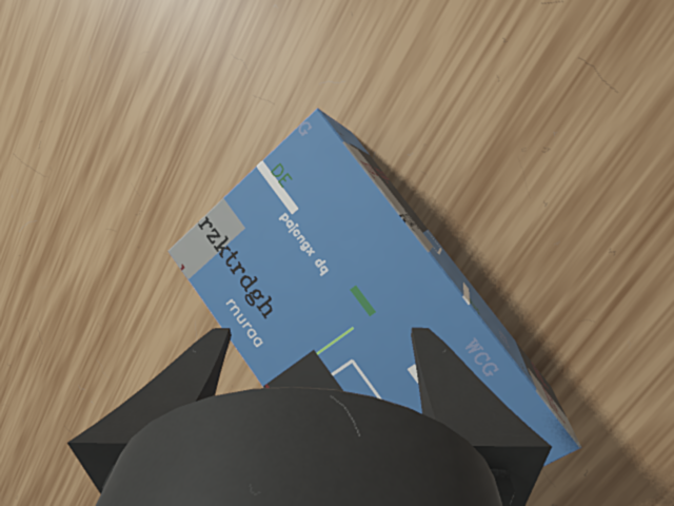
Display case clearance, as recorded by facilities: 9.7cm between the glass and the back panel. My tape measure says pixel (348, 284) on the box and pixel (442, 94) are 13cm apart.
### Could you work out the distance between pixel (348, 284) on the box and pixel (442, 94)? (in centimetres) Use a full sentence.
The direct distance between pixel (348, 284) on the box and pixel (442, 94) works out to 13cm.

